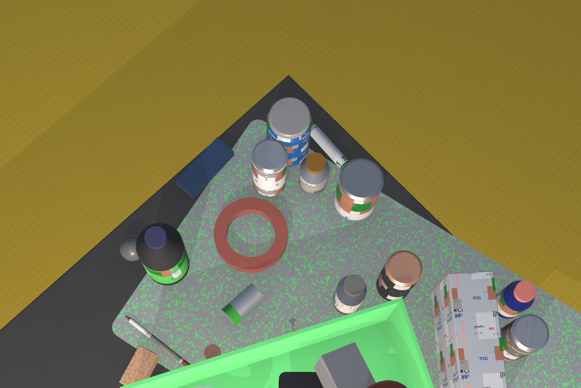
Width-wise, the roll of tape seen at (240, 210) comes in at 0.11m.
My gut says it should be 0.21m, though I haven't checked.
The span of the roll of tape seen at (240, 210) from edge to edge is 0.11m.
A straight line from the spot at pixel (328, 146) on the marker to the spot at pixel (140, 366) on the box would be 0.45m long.
